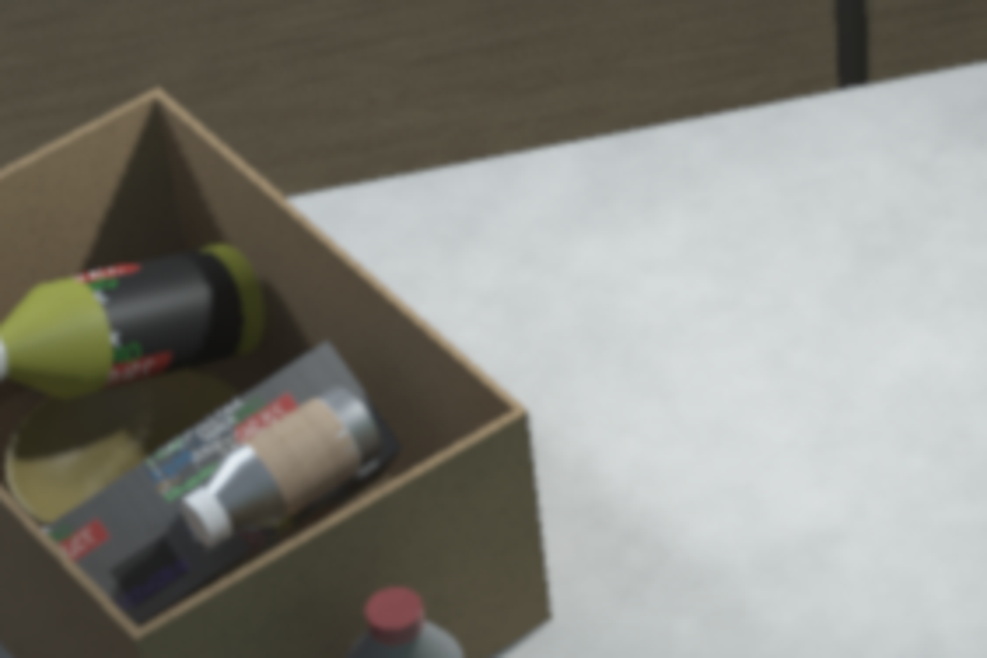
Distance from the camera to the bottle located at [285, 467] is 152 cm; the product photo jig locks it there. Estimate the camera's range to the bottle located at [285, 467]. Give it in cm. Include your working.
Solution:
Depth: about 152.0 cm (given)
There's nothing to calculate: the depth is 152.0 cm.
